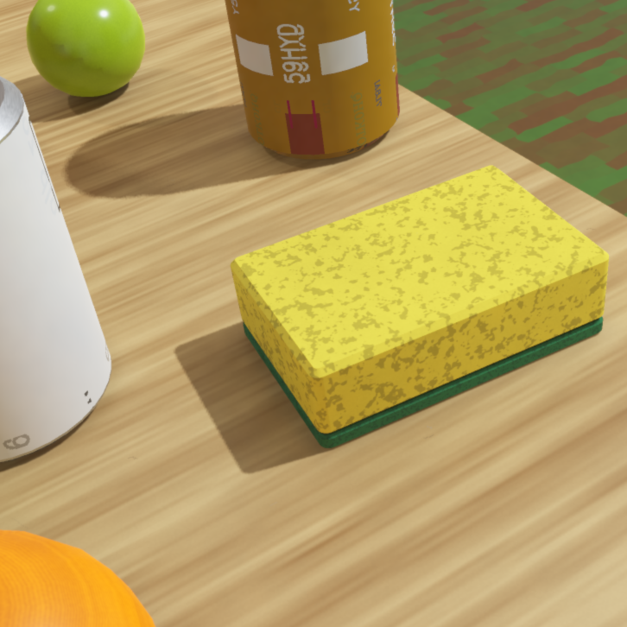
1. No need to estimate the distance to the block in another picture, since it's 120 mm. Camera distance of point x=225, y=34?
Roughly 573 mm
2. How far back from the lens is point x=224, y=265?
Roughly 396 mm
